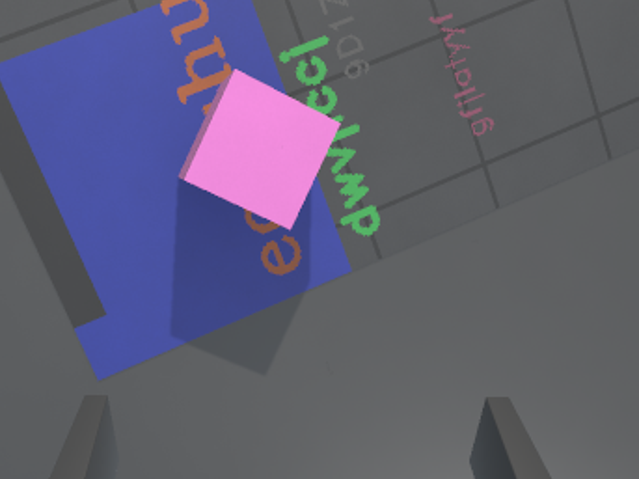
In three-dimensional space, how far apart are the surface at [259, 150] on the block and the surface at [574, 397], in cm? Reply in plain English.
roughly 16.2 cm
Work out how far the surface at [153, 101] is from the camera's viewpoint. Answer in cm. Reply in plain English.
Somewhere near 20.8 cm.
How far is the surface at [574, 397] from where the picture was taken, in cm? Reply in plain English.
Roughly 26.2 cm.
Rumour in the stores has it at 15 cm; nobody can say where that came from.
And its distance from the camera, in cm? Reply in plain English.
About 26.2 cm from the camera.
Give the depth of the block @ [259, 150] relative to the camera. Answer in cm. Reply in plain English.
About 18.5 cm from the camera.
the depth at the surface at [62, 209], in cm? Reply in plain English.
I'd estimate 20.5 cm.
